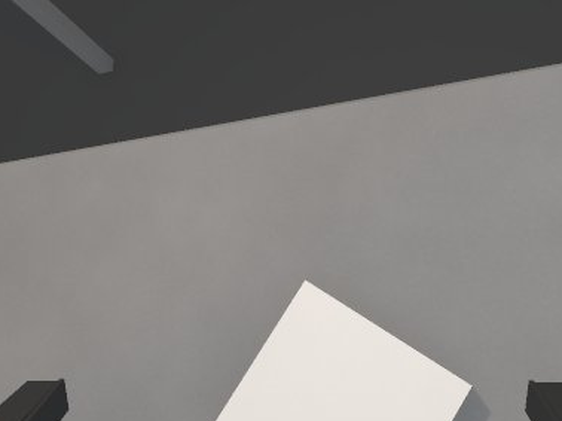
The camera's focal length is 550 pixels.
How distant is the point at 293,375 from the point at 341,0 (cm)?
About 124.6 centimetres, straight-line.
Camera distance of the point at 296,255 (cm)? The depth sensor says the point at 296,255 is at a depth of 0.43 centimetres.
That 0.43 centimetres doesn't fit this picture. I'd estimate 14.7 centimetres.
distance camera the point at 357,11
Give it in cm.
The point at 357,11 sits about 123.2 centimetres away.
